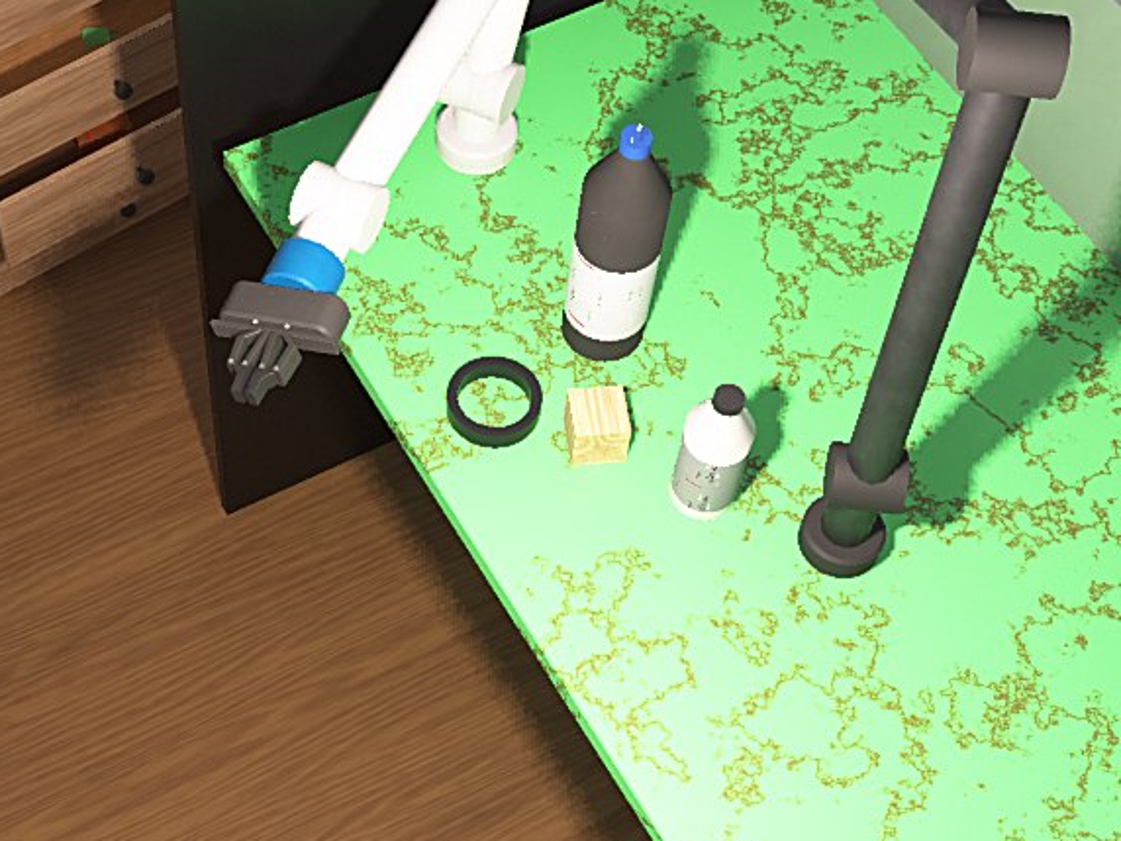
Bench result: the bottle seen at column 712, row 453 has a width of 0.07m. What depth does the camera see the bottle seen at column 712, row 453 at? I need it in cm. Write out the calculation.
Actual span ≈ 7.0 cm (from the question)
Edges: (680, 442), (746, 459)
Span in the image = sqrt((746 - 680)^2 + (459 - 442)^2) = 68 px
Focal length ≈ 2040 px
Depth = focal length * actual span / span in the image = 2040 * 7.0 / 68 = 210.0 cm
